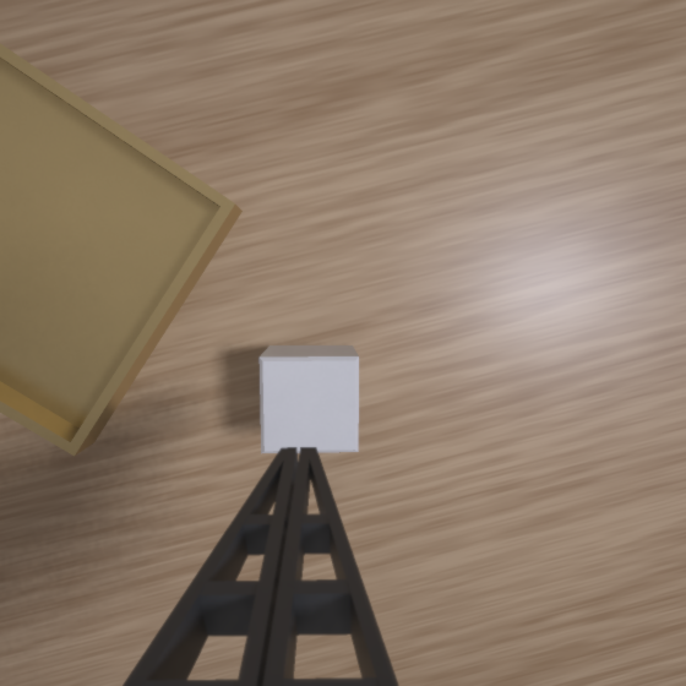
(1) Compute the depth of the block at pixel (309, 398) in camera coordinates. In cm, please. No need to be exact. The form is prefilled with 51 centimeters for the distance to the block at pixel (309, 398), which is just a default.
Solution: 13
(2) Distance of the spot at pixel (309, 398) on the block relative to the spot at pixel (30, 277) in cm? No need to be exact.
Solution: 10
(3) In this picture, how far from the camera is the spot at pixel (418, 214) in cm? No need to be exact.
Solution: 16
